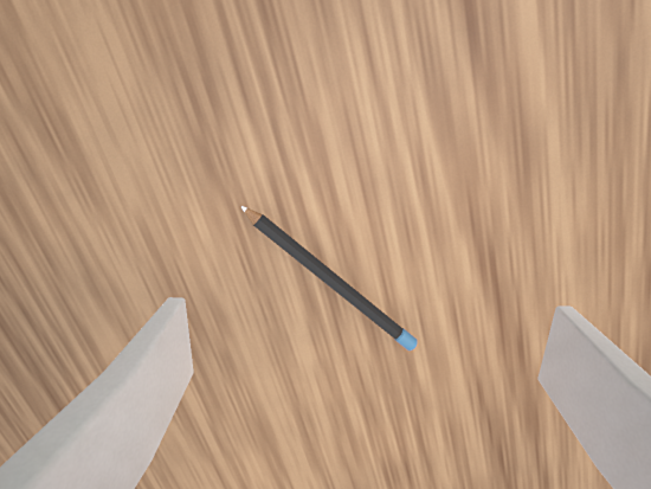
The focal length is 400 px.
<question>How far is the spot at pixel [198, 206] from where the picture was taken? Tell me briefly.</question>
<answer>That's 20 centimetres.</answer>
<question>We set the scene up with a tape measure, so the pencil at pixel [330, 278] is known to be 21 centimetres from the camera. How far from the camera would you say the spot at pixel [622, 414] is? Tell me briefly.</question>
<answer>It's 7.3 centimetres away.</answer>
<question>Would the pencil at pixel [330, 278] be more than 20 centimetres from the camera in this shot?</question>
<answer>yes</answer>
